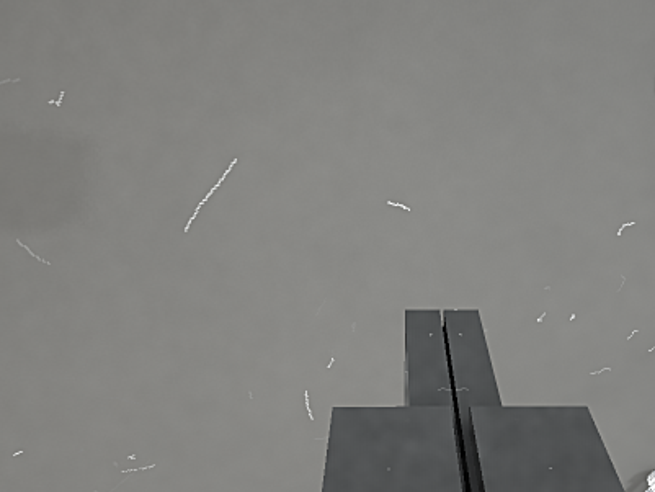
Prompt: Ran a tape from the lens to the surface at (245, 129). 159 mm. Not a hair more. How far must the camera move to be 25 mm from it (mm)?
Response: 134 mm

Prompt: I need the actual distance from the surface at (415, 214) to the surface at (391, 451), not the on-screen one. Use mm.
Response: 110 mm

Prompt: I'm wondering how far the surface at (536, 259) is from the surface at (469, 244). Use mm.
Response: 28 mm

